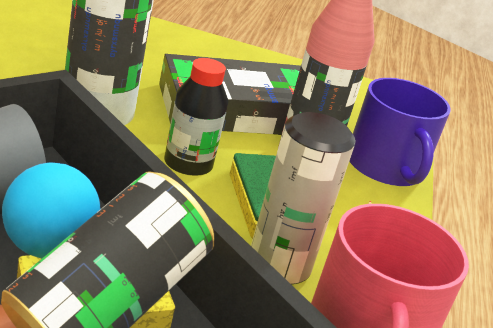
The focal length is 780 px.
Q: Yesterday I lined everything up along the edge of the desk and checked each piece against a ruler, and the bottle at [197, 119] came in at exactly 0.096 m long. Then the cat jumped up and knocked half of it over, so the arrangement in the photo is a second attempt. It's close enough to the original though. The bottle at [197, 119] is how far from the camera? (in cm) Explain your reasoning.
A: Physical size = 9.6 cm (your figure)
Opposite edges: (185, 173), (211, 59)
Apparent size = √((211 - 185)² + (173 - 59)²) = 117 px
Distance from the camera = focal length × physical size / apparent size = 780 × 9.6 / 117 = 64.0 cm
